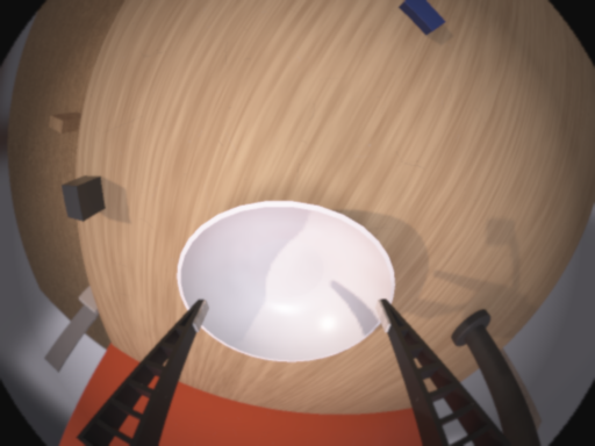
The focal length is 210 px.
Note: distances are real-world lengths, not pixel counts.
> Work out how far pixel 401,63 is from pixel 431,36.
Looks like 5.3 centimeters.
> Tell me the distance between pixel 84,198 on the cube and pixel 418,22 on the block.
Around 36.6 centimeters.
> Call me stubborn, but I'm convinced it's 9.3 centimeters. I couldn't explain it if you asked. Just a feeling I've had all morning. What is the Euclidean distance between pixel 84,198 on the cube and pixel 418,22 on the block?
The distance is about 36.6 centimeters.
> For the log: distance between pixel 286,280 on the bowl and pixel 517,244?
They're about 36.2 centimeters apart.
